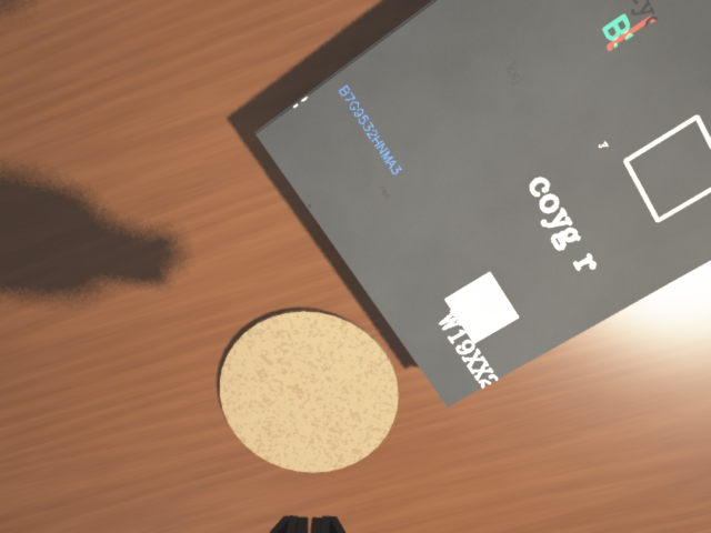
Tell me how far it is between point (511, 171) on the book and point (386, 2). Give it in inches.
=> 3.5 inches
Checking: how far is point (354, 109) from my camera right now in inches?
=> 7.5 inches
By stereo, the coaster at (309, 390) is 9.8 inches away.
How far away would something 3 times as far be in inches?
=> 29.4 inches
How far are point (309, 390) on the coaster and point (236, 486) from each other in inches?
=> 3 inches
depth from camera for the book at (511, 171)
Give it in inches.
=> 7.6 inches
